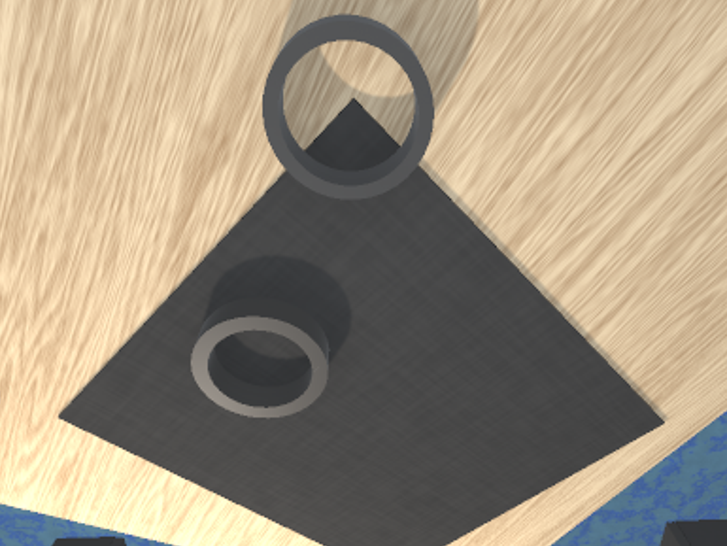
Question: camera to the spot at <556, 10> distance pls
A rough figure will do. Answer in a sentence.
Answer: The range from the camera to the spot at <556, 10> is 30 centimeters.

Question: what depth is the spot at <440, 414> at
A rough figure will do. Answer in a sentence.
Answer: Seen from the camera, the spot at <440, 414> lies at a depth of 45 centimeters.

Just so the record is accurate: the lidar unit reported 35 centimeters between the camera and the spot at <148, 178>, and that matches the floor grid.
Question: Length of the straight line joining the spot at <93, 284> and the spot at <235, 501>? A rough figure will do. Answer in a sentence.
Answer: Measured in 3D, the distance from the spot at <93, 284> to the spot at <235, 501> is 26 centimeters.

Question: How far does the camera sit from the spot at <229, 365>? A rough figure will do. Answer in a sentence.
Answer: The distance from the camera to the spot at <229, 365> is 42 centimeters.

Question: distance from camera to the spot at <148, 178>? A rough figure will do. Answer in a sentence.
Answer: The distance from the camera to the spot at <148, 178> is 35 centimeters.

